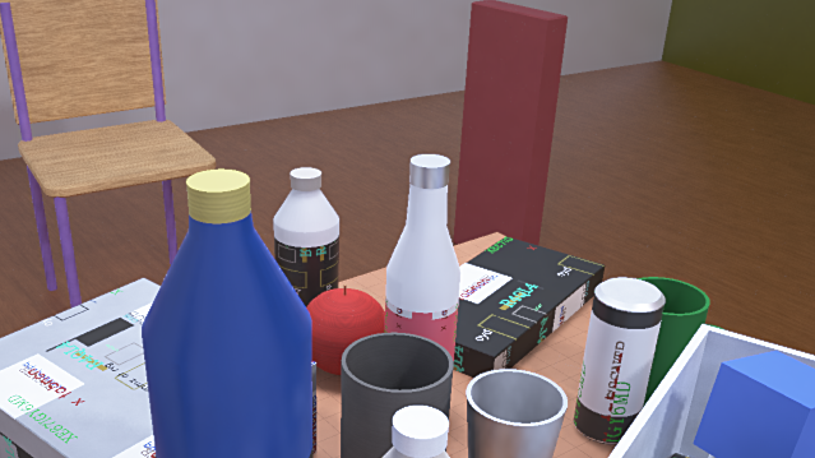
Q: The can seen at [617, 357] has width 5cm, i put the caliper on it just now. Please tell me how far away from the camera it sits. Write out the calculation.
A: Physical size = 5.0 cm (from the question)
Edge pixels: (585, 355), (650, 366)
Apparent size = √((650 − 585)² + (366 − 355)²) = 66 px
Focal length ≈ 890 px
Distance from the camera = focal length × physical size ÷ apparent size = 890 × 5.0 ÷ 66 = 67.4 cm
